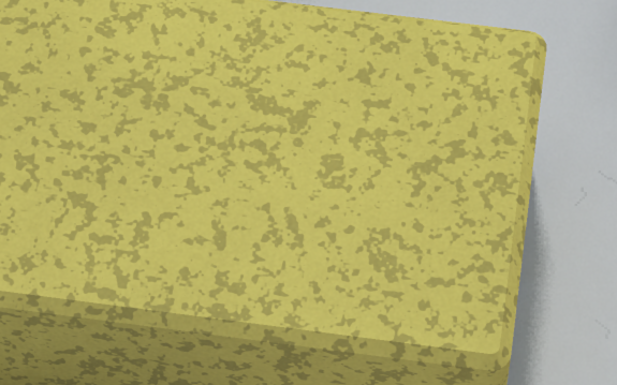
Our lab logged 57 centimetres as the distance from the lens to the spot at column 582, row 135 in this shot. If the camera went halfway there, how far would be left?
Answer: 28.5 centimetres
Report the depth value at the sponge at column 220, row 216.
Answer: 51.4 centimetres
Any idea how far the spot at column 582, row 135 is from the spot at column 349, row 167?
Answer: 6.8 centimetres
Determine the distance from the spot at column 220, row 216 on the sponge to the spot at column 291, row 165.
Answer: 1.6 centimetres
